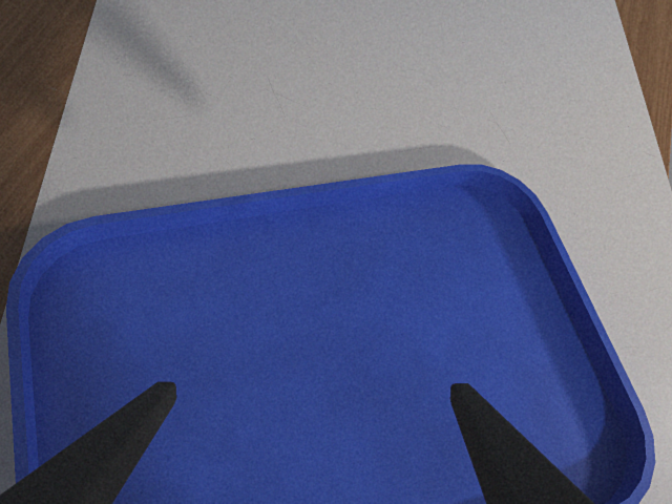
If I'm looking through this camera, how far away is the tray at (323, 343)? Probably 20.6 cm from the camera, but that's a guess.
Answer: ~30.1 cm
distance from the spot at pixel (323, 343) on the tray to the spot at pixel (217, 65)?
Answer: ~19.7 cm
